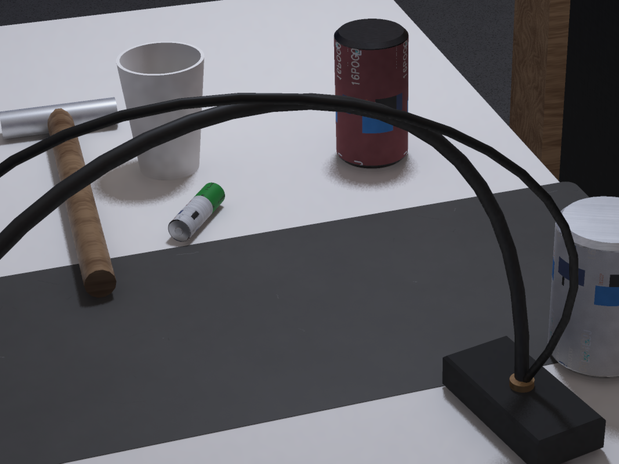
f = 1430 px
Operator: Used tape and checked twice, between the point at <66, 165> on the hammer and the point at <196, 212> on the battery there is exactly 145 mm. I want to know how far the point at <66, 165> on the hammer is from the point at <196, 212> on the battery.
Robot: Going straight from the point at <66, 165> on the hammer to the point at <196, 212> on the battery covers 145 mm.
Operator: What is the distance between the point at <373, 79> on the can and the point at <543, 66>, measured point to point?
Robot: The Euclidean distance from the point at <373, 79> on the can to the point at <543, 66> measures 884 mm.
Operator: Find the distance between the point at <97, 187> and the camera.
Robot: The range from the camera to the point at <97, 187> is 1280 mm.
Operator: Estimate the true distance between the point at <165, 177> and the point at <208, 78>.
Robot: Measured point to point, the point at <165, 177> and the point at <208, 78> are 230 mm apart.
